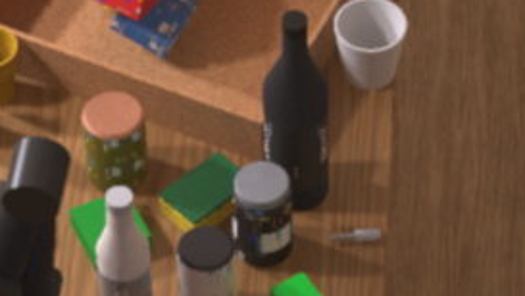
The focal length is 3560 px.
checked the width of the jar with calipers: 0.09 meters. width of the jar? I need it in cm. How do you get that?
Actual span = 9.0 cm (your figure)
No estimate is needed, so the answer is 9.0 cm.
